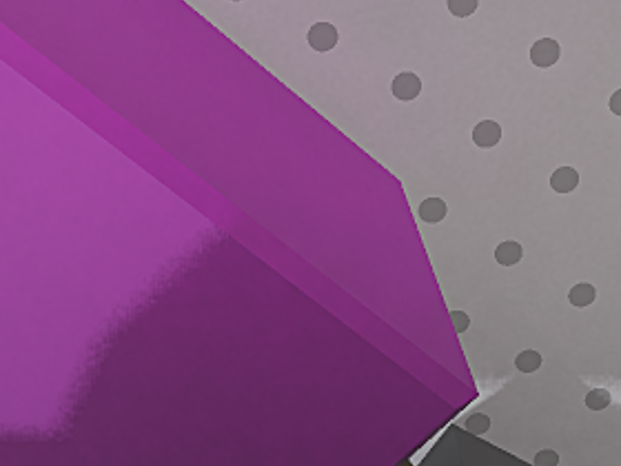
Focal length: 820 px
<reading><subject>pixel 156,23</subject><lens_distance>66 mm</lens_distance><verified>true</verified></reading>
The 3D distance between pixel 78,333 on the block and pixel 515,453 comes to 71 mm.
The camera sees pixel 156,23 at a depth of 66 mm.
